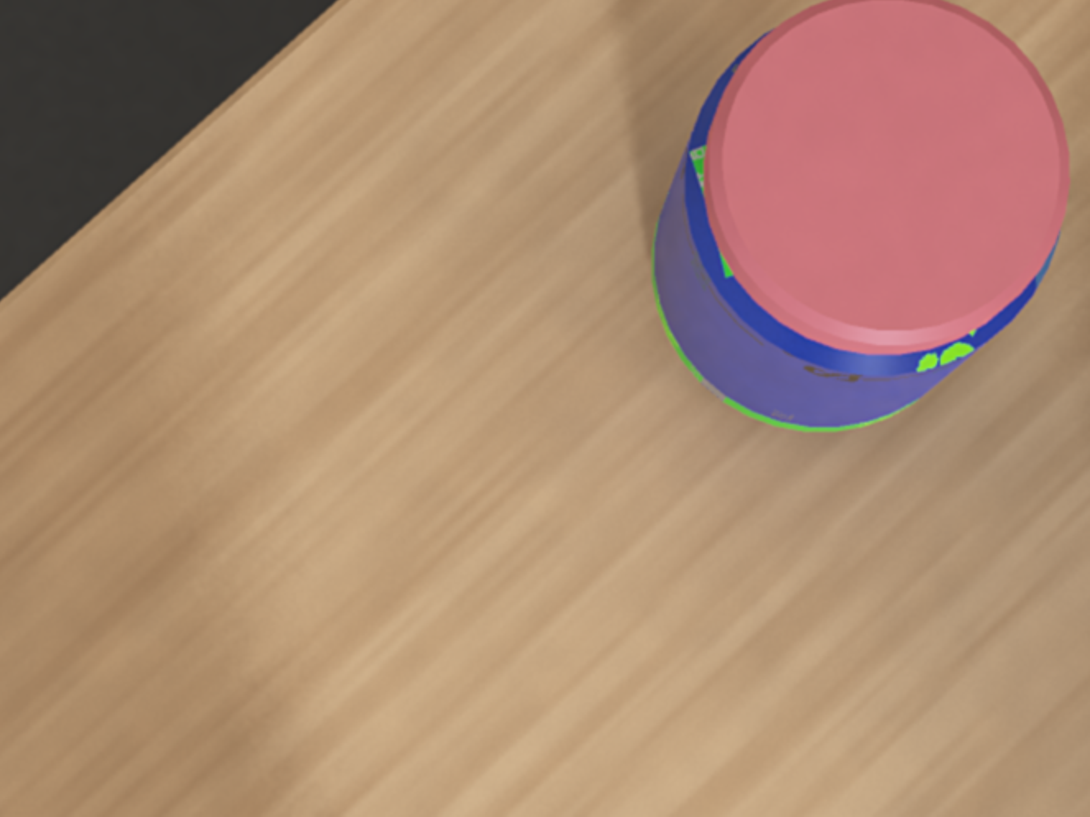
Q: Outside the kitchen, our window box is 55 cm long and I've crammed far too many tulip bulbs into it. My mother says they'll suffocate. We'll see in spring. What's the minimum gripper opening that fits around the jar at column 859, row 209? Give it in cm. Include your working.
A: Distance ≈ 53.8 cm
Edges: (733, 63), (974, 352)
Span in pixels = √((974 - 733)² + (352 - 63)²) = 376 px
Focal length ≈ 3340 px
True span = distance · span in pixels / focal length = 53.8 · 376 / 3340 = 6.1 cm
